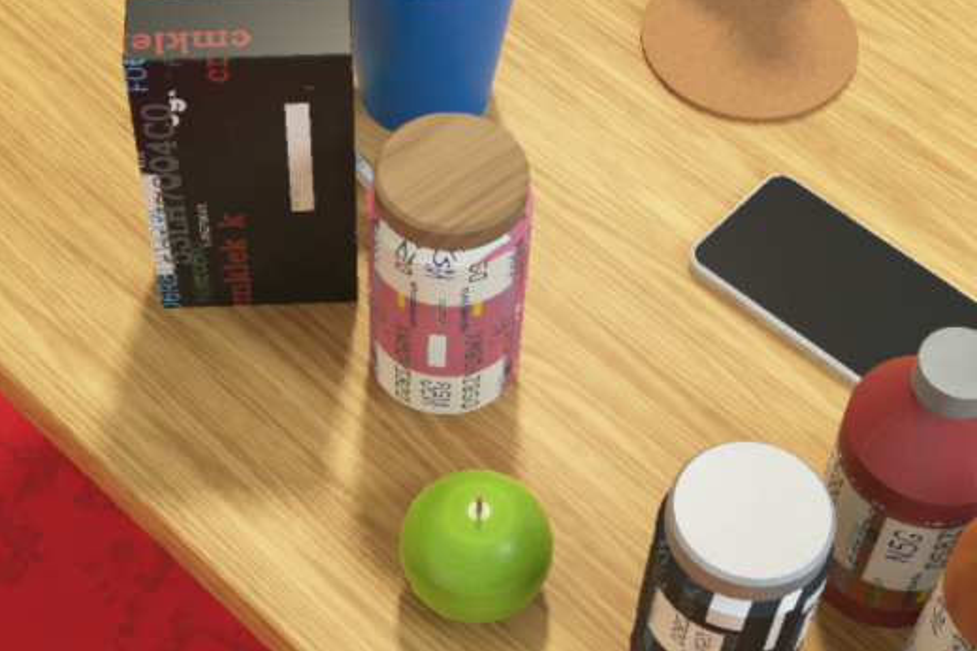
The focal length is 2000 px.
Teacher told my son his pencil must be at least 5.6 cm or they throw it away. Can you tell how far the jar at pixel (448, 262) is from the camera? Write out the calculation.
Actual size ≈ 6.3 cm
Endpoints: (368, 263), (528, 263)
Size in pixels = 528 − 368 = 160 px
Depth = focal length × actual size ÷ size in pixels = 2000 × 6.3 ÷ 160 = 78.8 cm
